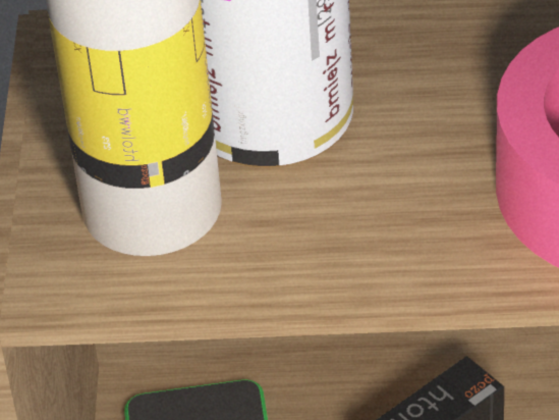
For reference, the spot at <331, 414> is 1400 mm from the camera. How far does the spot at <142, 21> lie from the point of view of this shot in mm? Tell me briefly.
The depth of the spot at <142, 21> is 982 mm.
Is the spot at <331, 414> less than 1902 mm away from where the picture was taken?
Yep.
